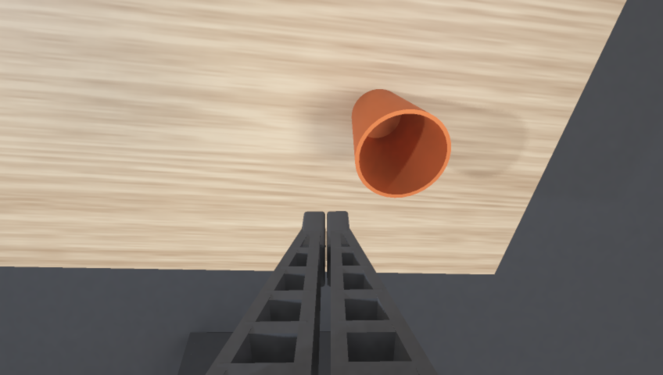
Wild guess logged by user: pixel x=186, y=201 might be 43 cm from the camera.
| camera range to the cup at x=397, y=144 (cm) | 32 |
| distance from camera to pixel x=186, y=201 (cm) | 36 |
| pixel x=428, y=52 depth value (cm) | 31 |
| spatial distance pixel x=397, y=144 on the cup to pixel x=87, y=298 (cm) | 149 |
